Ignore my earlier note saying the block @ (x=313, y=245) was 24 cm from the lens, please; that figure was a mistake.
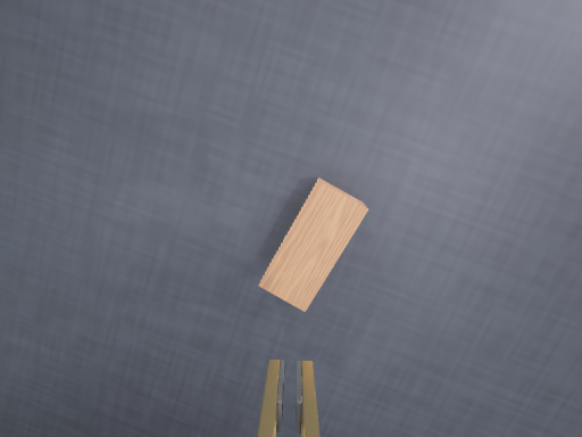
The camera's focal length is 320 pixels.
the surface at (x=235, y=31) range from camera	20.6 cm
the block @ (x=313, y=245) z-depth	19.6 cm
